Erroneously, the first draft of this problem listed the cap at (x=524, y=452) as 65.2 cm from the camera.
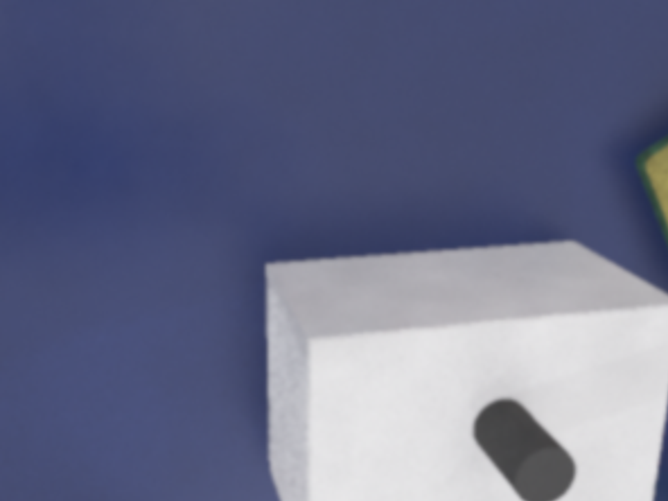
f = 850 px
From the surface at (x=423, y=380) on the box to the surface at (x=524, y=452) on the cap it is 3.6 cm.
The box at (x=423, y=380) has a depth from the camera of 25.1 cm.
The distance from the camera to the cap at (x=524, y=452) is 23.4 cm.
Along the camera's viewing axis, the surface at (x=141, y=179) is 28.1 cm out.
